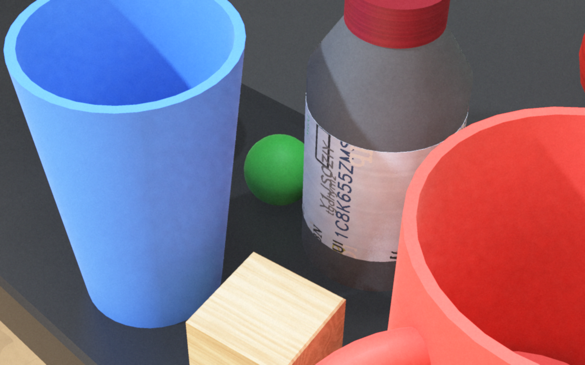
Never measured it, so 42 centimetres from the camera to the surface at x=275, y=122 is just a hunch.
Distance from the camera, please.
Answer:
40.1 centimetres
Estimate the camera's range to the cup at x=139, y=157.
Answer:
26.4 centimetres
